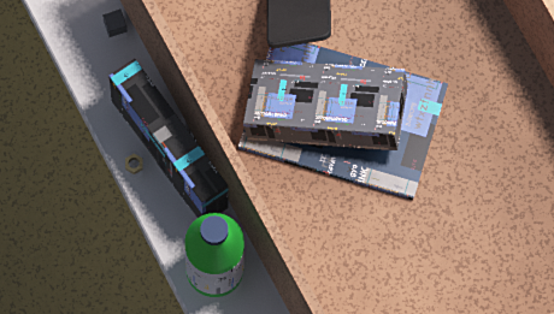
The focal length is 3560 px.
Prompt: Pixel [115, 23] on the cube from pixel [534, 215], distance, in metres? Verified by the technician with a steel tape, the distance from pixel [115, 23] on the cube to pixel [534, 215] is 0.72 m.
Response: From pixel [115, 23] on the cube to pixel [534, 215] it is 0.72 m.

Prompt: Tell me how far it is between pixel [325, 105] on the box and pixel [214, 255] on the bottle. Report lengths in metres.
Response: As the crow flies, pixel [325, 105] on the box to pixel [214, 255] on the bottle is 0.33 m.

